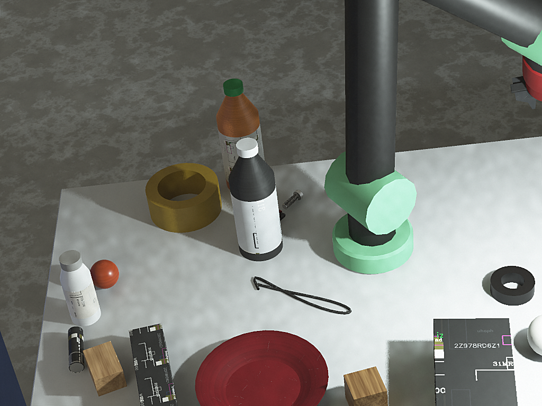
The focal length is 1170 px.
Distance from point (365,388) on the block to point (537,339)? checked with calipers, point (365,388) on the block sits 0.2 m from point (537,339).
0.2 m.

